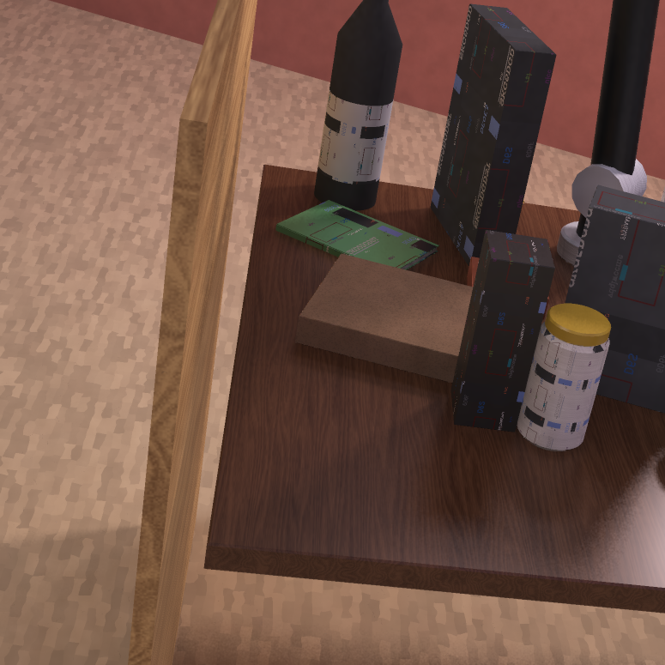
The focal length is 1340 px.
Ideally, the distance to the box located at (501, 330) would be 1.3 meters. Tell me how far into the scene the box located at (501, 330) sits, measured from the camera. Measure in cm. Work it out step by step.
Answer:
Real span ≈ 7.7 cm
Endpoints: (465, 324), (537, 339)
Span in the image = √((537 − 465)² + (339 − 324)²) = 74 px
Distance = focal length × real span ÷ span in the image = 1340 × 7.7 ÷ 74 = 139.4 cm
